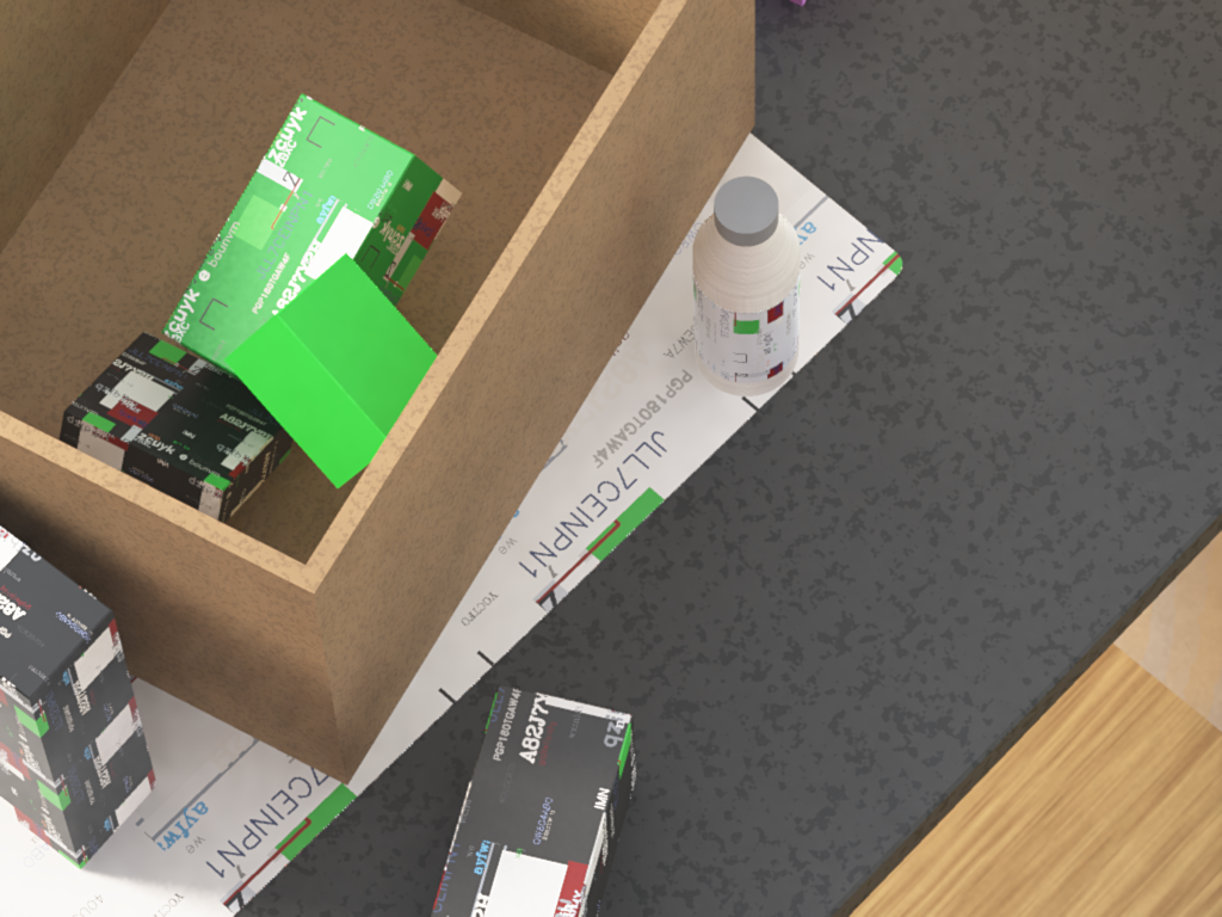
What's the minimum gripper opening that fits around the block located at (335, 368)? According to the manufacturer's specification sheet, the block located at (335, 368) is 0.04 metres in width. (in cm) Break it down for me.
Actual size = 4.0 cm (given)
Answer: 4.0 cm
